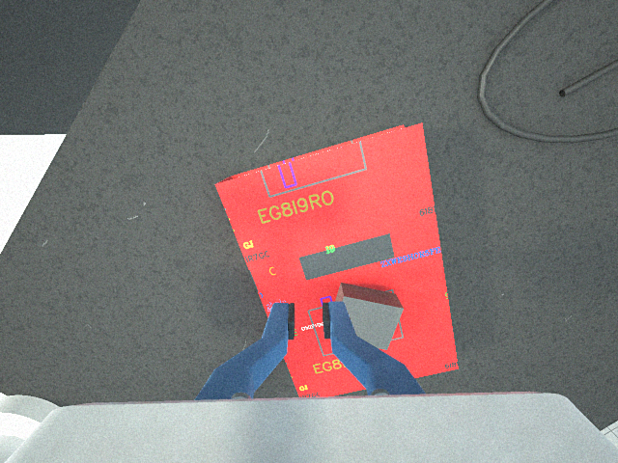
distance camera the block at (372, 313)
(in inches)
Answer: 6.7
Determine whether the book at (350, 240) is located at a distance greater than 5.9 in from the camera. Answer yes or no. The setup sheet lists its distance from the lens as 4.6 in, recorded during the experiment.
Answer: No.
